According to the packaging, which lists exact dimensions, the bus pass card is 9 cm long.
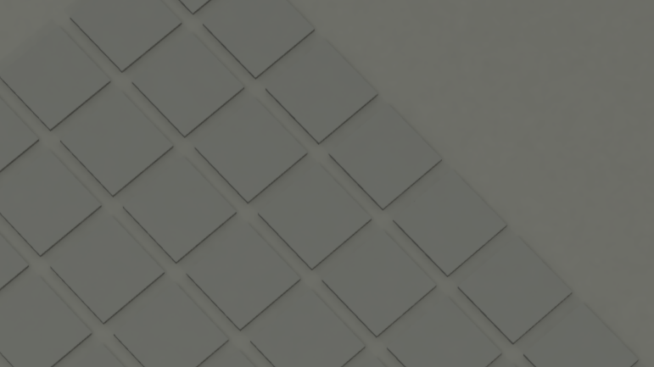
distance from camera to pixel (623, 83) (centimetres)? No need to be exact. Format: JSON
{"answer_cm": 88}
